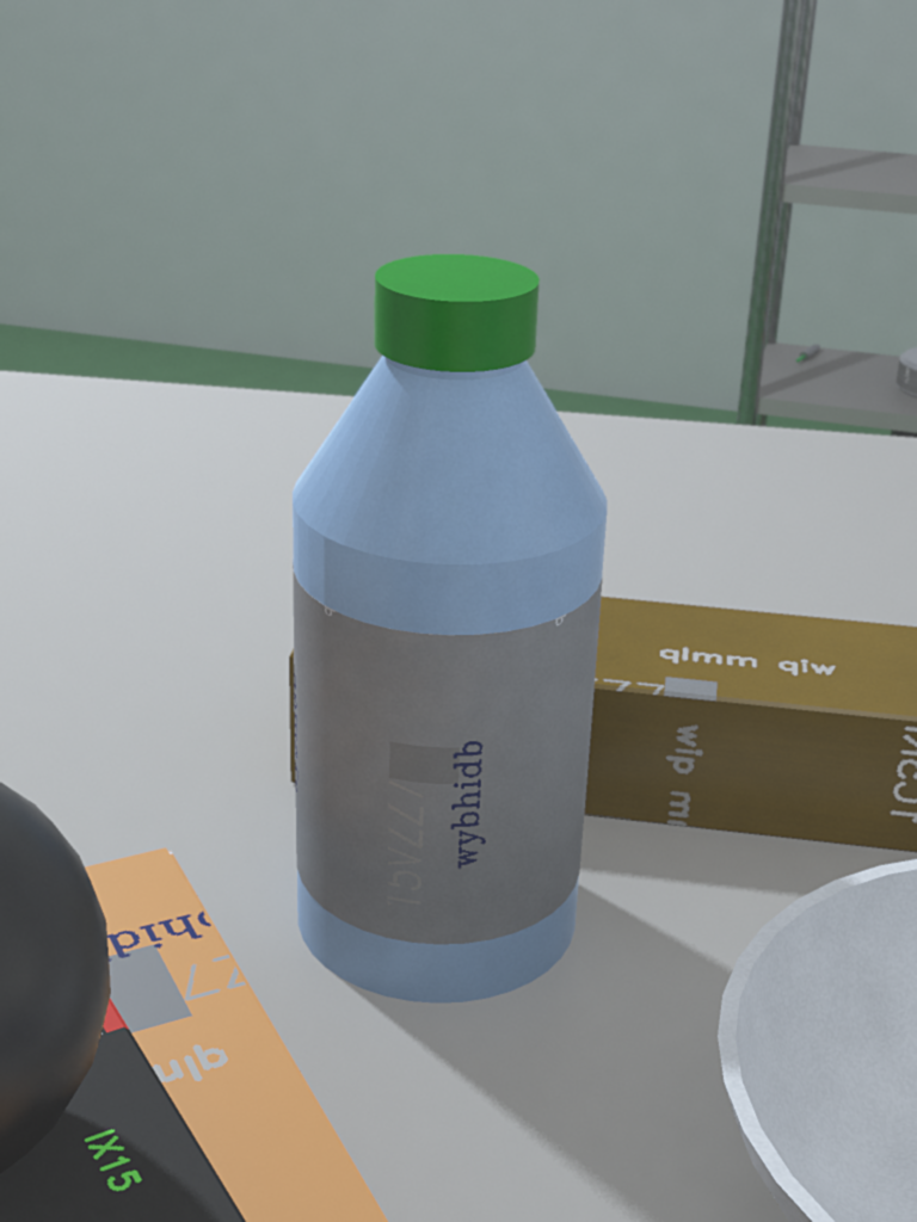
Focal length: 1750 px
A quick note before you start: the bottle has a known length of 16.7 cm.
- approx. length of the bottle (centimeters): 16.7
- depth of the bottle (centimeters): 35.8
